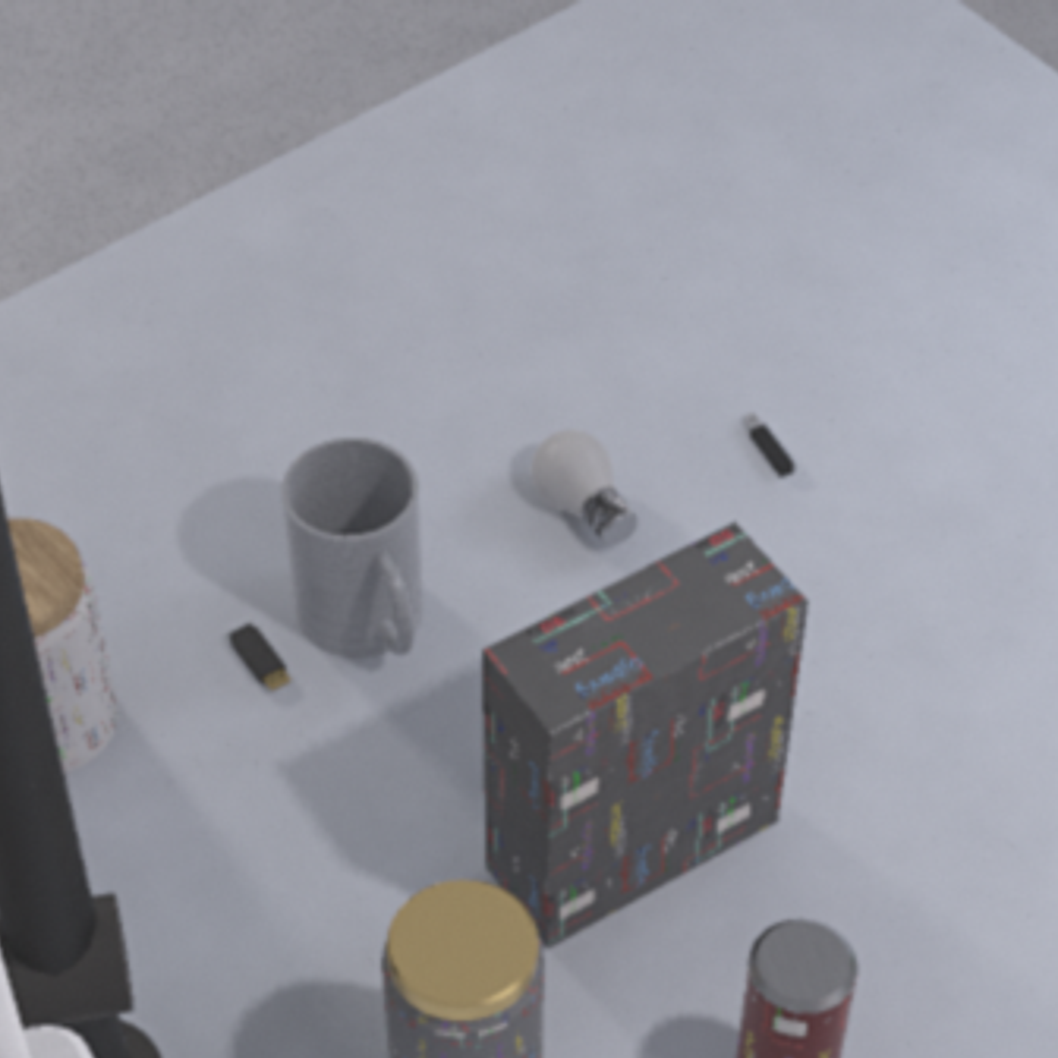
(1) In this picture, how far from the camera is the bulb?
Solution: Depth: 1.6 m.
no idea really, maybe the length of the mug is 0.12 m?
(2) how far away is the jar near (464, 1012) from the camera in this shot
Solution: About 1.27 m.
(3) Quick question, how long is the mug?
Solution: 0.13 m.
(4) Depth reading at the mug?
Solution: I'd say 1.51 m.
